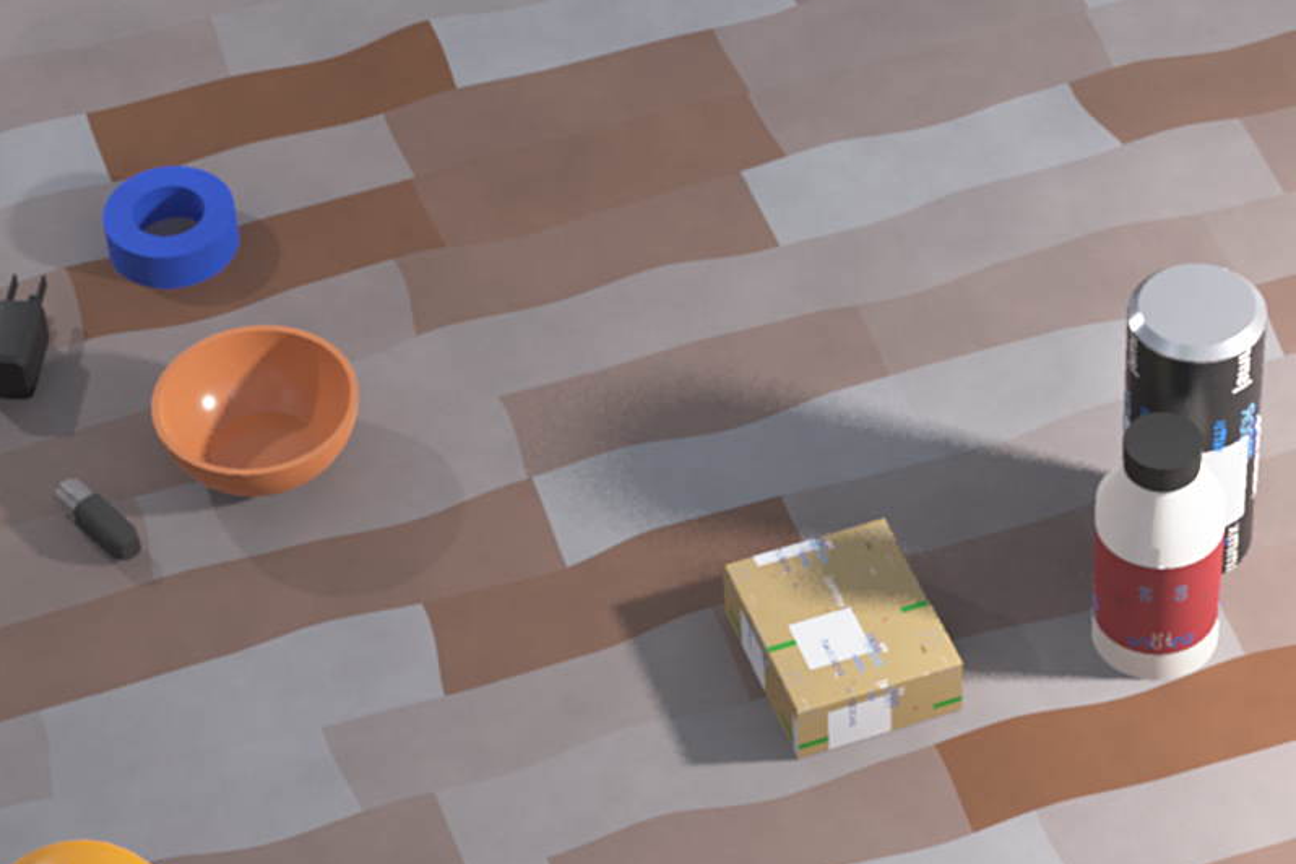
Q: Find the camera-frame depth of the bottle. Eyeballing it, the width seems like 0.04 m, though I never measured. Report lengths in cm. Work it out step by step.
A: Physical size ≈ 4.8 cm
Opposite edges: (1096, 544), (1222, 548)
Apparent size = sqrt((1222 - 1096)^2 + (548 - 544)^2) = 126 px
Focal length ≈ 4670 px
Distance = focal length * physical size / apparent size = 4670 * 4.8 / 126 = 177.9 cm
